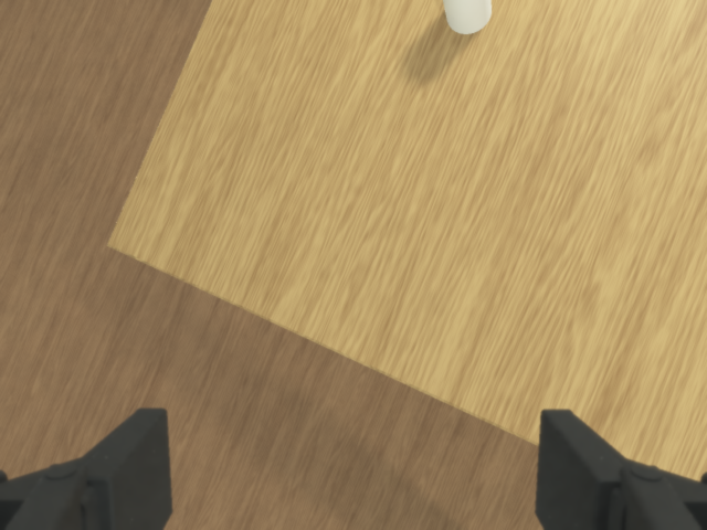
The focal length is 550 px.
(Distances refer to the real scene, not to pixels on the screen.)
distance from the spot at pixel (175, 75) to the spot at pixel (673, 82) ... 1.374m
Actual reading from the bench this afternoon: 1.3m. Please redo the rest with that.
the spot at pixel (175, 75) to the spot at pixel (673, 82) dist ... 1.3m
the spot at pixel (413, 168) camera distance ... 0.371m
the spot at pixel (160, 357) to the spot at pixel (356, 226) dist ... 1.046m
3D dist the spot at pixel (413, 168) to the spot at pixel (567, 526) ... 0.294m
